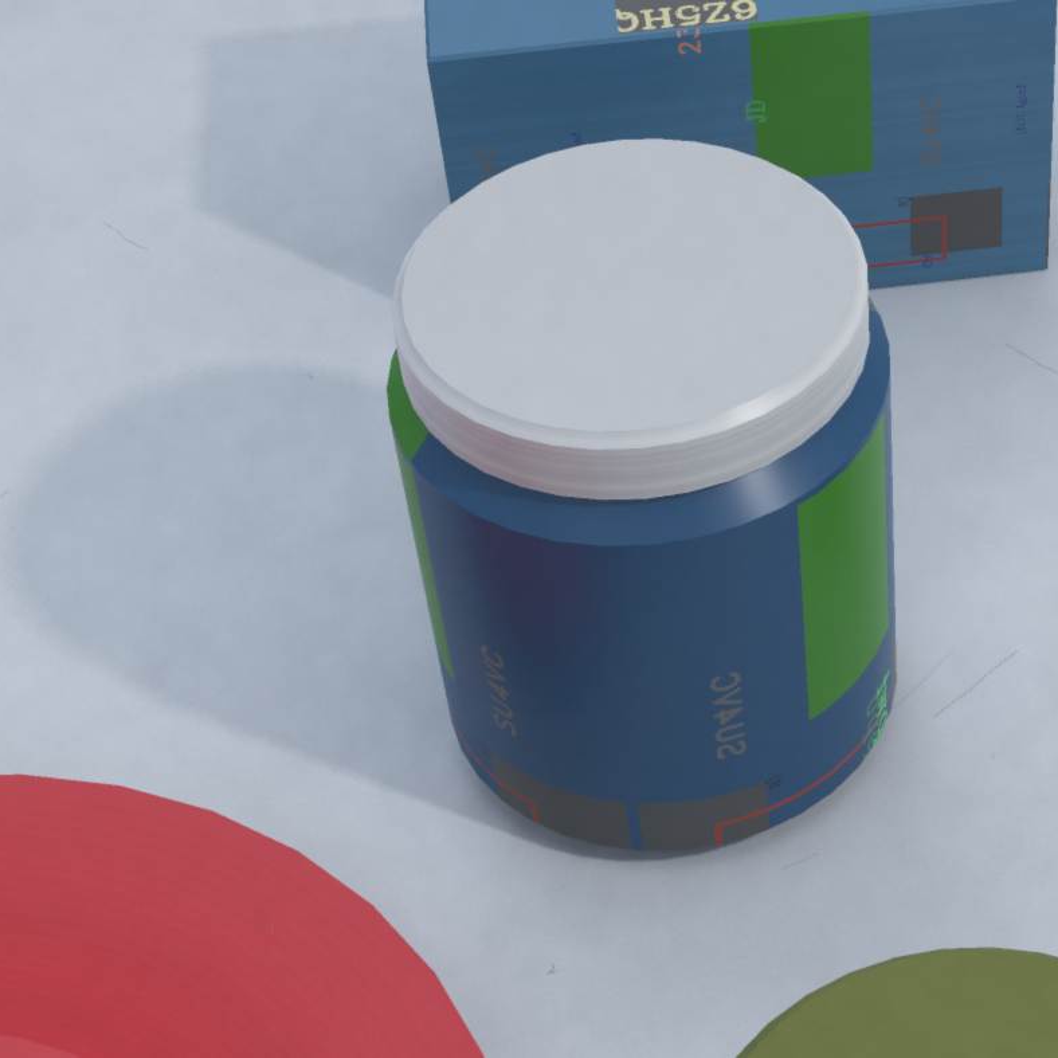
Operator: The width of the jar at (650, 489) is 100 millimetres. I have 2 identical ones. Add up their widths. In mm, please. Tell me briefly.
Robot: That comes to 200 millimetres.
